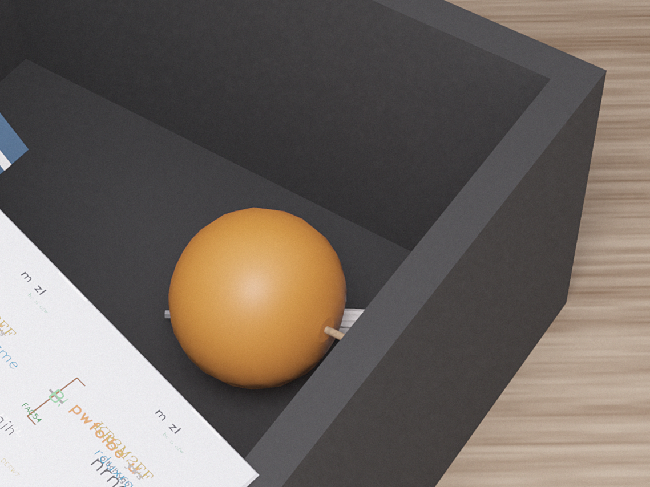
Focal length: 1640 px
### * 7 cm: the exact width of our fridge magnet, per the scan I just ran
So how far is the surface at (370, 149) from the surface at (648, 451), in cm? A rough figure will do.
That's roughly 14 cm.

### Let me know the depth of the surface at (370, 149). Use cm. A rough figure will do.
I'd say 59 cm.

